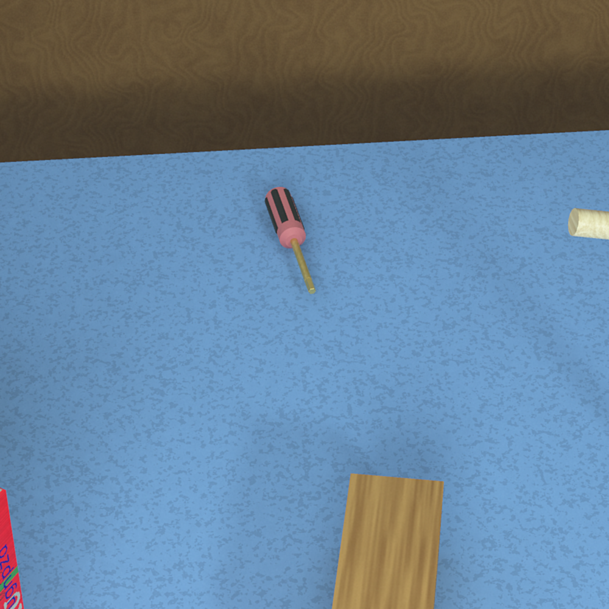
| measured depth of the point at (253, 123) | 144 centimetres |
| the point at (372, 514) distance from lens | 84.7 centimetres |
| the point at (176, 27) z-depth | 137.6 centimetres |
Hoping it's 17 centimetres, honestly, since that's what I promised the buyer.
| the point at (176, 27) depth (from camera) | 137.6 centimetres |
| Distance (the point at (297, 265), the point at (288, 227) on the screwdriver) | 2.3 centimetres |
